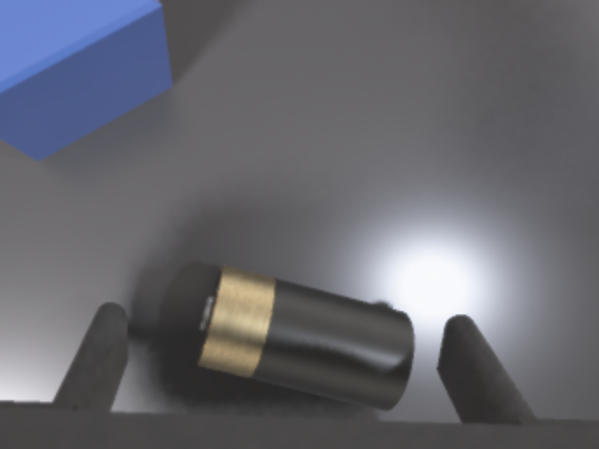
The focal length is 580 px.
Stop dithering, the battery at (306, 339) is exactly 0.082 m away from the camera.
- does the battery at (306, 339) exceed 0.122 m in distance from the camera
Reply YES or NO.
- NO
